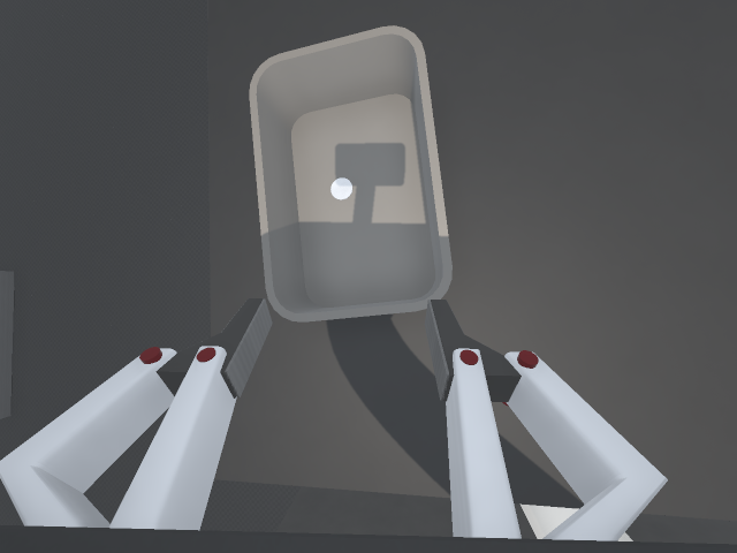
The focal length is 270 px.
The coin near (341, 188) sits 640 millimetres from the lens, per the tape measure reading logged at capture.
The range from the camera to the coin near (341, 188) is 640 millimetres.
